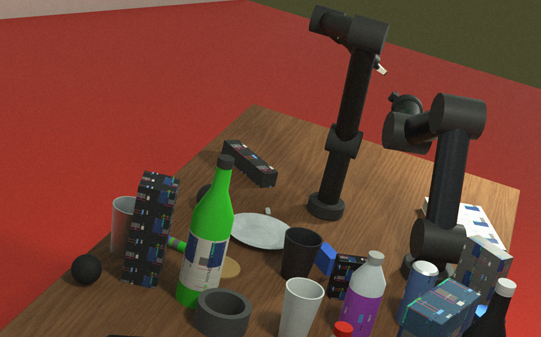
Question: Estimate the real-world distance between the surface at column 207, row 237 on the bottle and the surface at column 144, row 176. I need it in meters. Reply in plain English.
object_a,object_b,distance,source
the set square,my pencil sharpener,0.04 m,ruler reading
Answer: The surface at column 207, row 237 on the bottle and the surface at column 144, row 176 are 0.17 m apart.

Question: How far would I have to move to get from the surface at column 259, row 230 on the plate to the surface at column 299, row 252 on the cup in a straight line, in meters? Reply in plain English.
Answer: The direct distance between the surface at column 259, row 230 on the plate and the surface at column 299, row 252 on the cup works out to 0.22 m.

